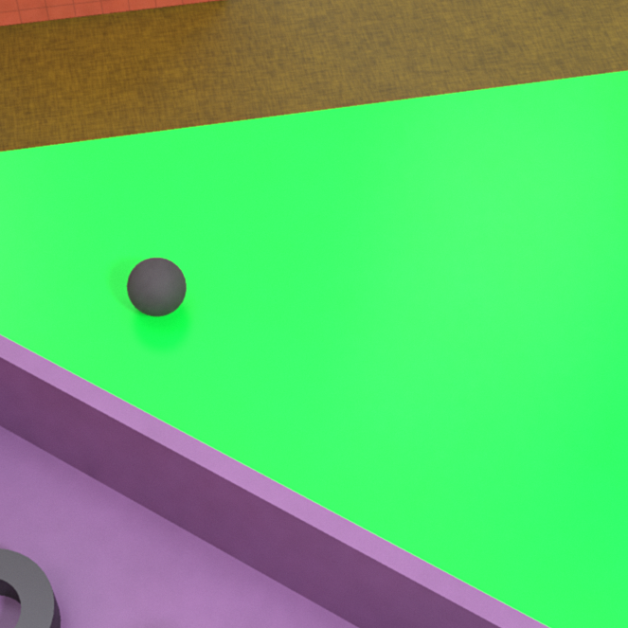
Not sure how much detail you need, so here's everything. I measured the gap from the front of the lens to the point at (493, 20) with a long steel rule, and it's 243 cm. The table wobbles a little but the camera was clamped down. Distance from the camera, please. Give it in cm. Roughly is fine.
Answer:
243
